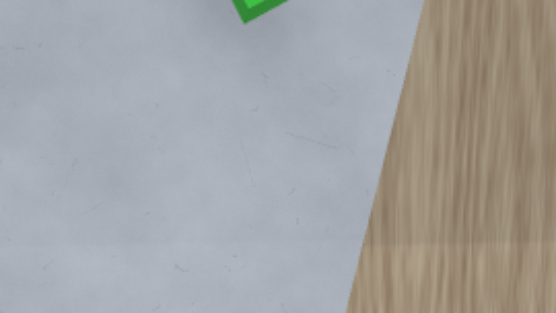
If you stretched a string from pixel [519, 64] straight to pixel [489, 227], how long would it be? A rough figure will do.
9 centimetres.
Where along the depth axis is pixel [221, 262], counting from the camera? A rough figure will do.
31 centimetres.
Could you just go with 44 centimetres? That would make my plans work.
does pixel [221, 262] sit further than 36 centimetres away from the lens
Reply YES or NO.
NO.
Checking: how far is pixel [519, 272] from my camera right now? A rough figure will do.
33 centimetres.
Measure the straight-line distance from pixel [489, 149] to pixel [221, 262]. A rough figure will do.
15 centimetres.
